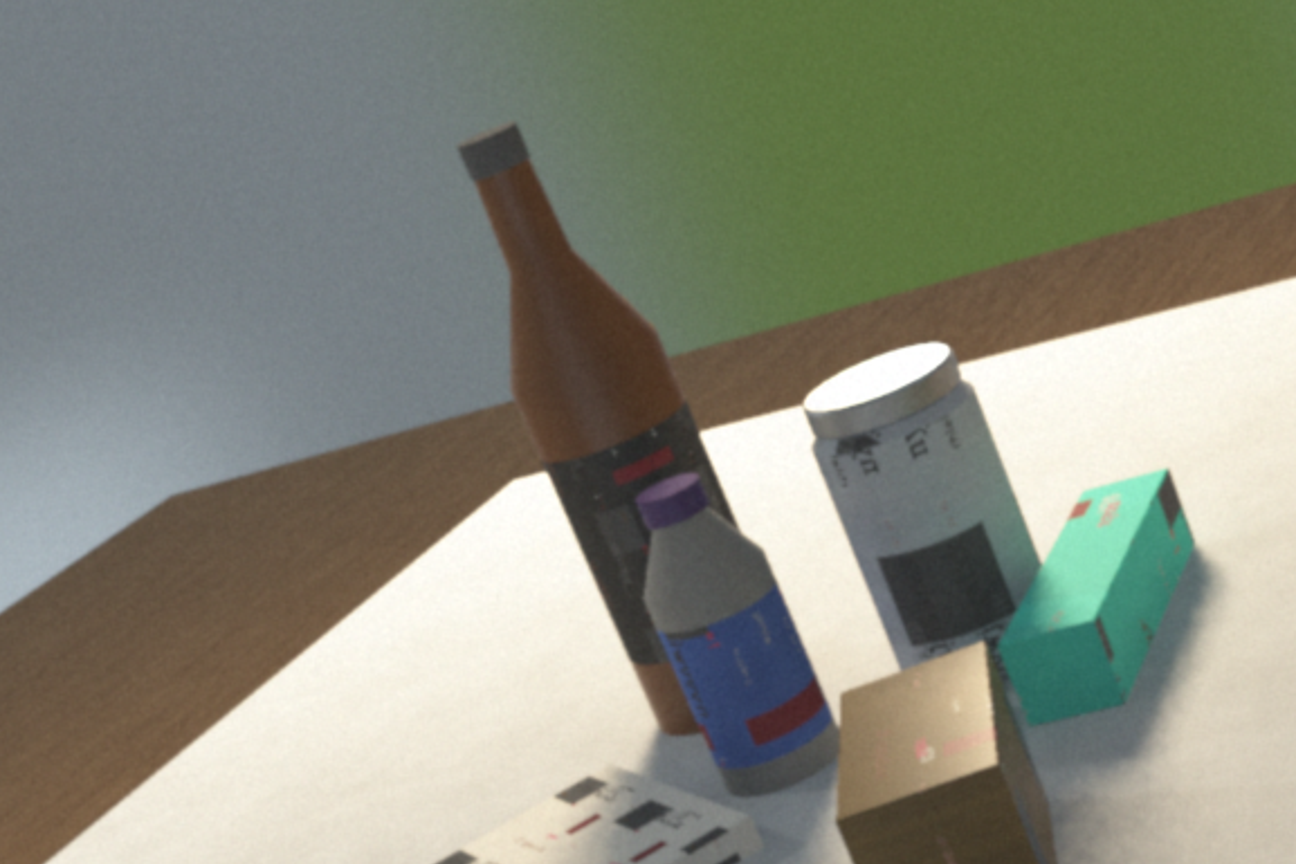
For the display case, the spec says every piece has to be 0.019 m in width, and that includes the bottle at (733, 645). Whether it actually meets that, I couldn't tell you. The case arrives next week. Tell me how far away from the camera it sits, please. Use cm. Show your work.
Real size ~ 5.7 cm
Edges: (669, 658), (787, 608)
Size in the image = sqrt((787 - 669)**2 + (658 - 608)**2) = 128 px
Focal length ~ 2760 px
Depth = focal length * real size / size in the image = 2760 * 5.7 / 128 = 122.9 cm
